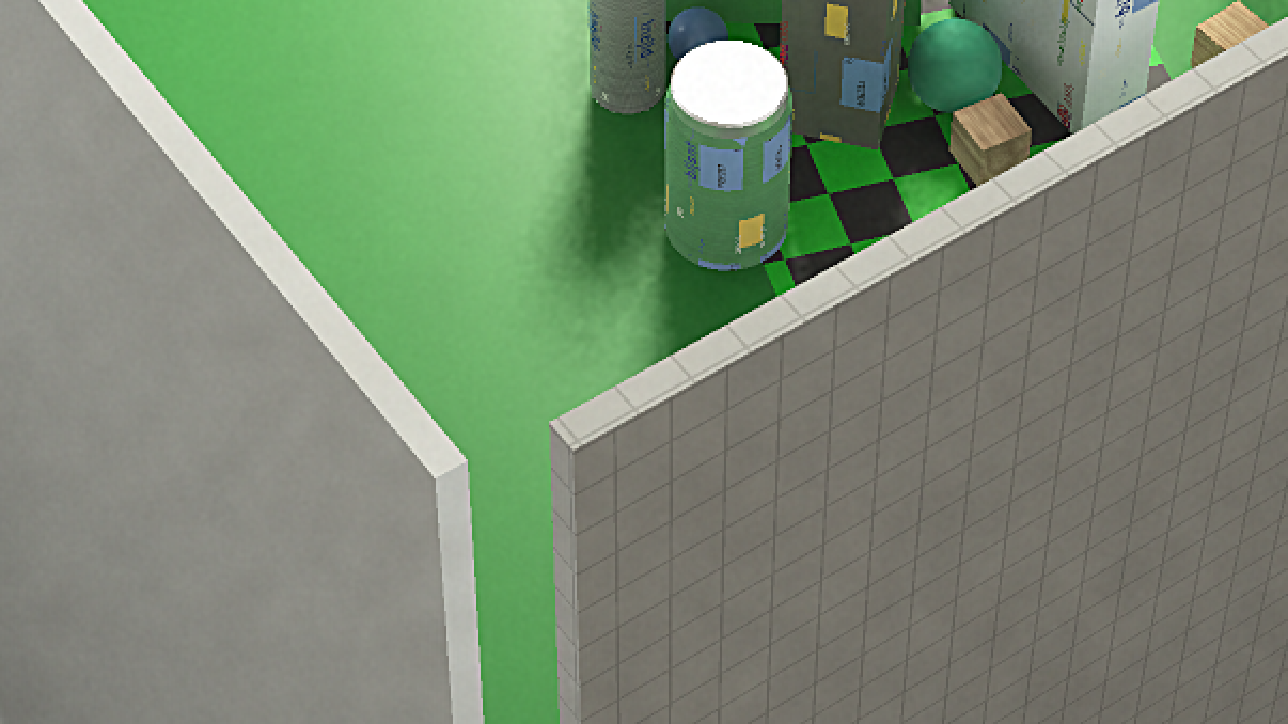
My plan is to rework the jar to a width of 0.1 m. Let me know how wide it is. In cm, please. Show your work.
Depth ≈ 254.9 cm
Edge pixels: (665, 155), (789, 155)
Span in pixels = 789 − 665 = 124 px
Focal length ≈ 3860 px
Physical span = depth × span in pixels ÷ focal length = 254.9 × 124 ÷ 3860 = 8.2 cm
